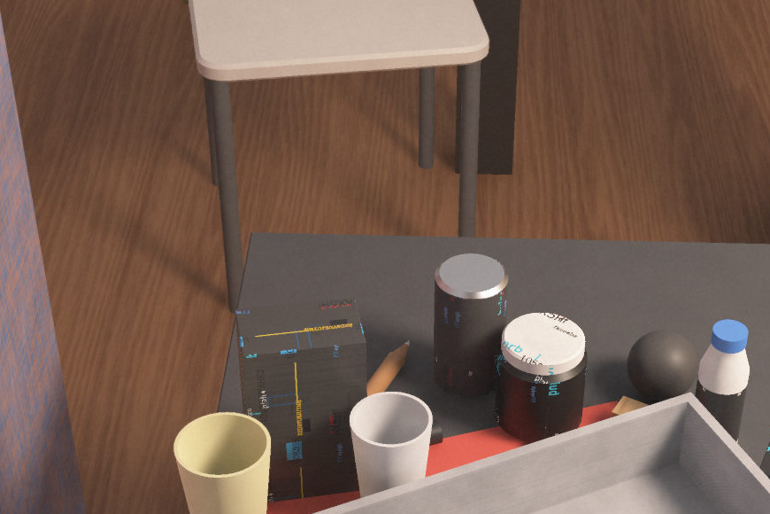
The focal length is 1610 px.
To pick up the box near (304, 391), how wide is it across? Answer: Looks like 0.1 metres.
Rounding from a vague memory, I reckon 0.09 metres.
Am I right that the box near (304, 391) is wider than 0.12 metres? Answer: no
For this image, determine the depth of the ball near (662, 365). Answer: It's roughly 1.44 metres from the lens.
